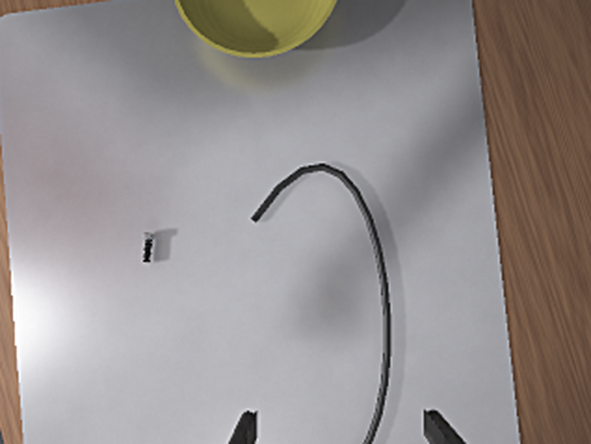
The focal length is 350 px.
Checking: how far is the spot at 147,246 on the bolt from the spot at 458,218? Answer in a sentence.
Taking depth into account, the spot at 147,246 on the bolt and the spot at 458,218 are 22.6cm apart.
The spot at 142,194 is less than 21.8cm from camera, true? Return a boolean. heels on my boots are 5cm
false
